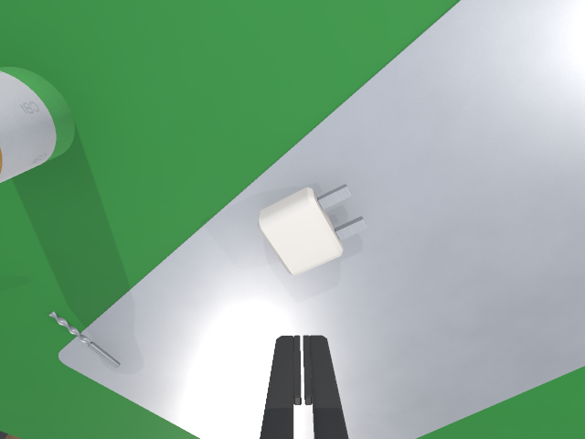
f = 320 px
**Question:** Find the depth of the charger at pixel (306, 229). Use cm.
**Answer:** about 16.8 centimetres

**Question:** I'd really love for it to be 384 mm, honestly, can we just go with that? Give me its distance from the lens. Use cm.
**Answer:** about 16.8 centimetres

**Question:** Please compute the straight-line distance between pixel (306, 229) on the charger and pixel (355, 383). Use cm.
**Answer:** about 16.5 centimetres

